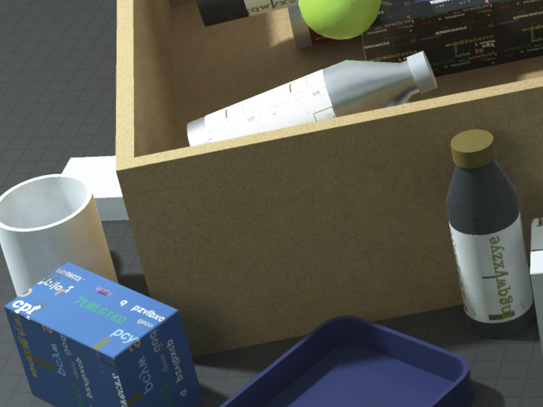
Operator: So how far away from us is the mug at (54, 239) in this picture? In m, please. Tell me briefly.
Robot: The z-distance from the camera to the mug at (54, 239) is 1.54 meters.
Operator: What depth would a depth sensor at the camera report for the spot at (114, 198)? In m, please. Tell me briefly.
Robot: The spot at (114, 198) is at a depth of 1.7 meters.
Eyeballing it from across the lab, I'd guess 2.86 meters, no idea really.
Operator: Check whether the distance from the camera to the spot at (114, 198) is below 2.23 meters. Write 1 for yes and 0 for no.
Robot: 1
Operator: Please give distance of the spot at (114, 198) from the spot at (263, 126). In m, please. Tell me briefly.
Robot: The spot at (114, 198) and the spot at (263, 126) are 0.21 meters apart.
